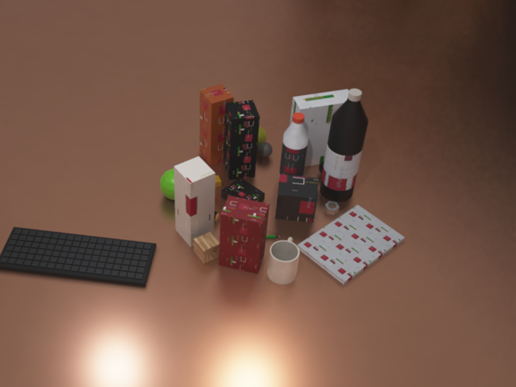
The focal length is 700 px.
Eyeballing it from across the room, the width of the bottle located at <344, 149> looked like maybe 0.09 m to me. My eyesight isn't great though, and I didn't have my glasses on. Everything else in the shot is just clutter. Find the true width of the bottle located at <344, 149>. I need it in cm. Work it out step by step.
Depth ≈ 172.1 cm
Edges: (327, 141), (362, 148)
Apparent size = √((362 - 327)² + (148 - 141)²) = 36 px
Real size = depth · apparent size / focal length = 172.1 · 36 / 700 = 8.9 cm
